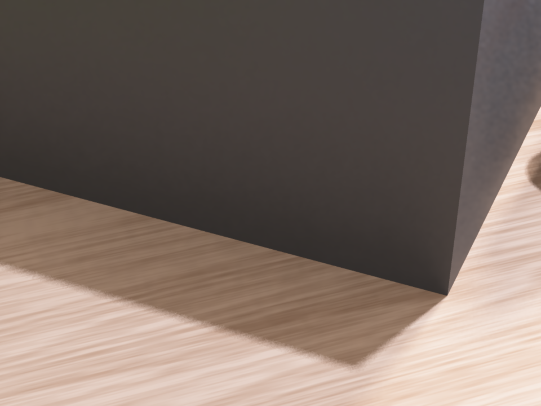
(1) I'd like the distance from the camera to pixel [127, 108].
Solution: Approximately 757mm
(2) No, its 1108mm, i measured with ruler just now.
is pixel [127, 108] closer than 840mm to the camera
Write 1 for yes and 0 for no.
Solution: 0
